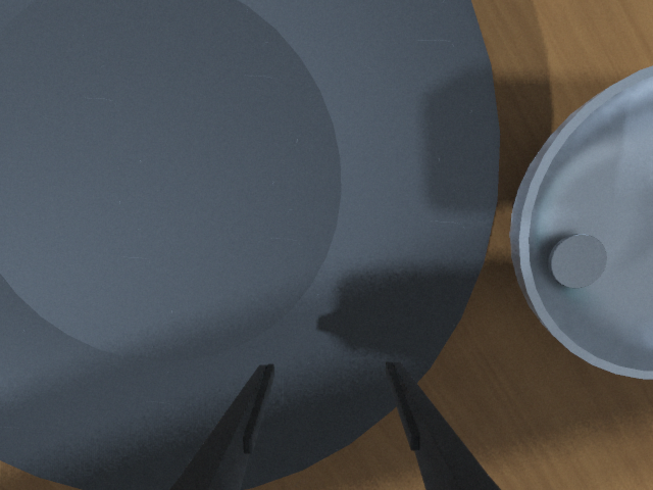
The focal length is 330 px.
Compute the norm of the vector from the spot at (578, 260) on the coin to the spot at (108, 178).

19 centimeters.

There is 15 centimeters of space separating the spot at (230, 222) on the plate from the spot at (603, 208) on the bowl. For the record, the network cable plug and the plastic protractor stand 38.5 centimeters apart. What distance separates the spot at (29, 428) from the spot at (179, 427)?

6.2 centimeters.

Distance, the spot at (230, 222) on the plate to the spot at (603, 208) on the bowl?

15 centimeters.

